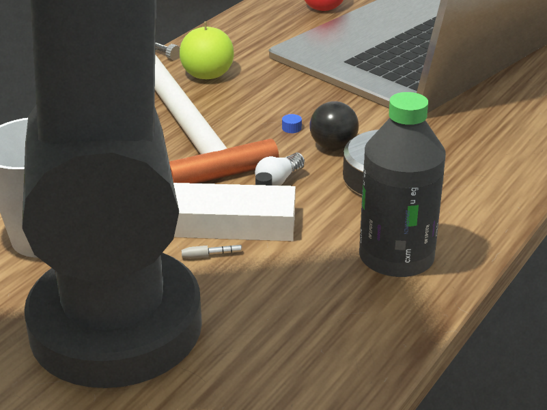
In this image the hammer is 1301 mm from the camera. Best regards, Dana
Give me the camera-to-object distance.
1301 mm.

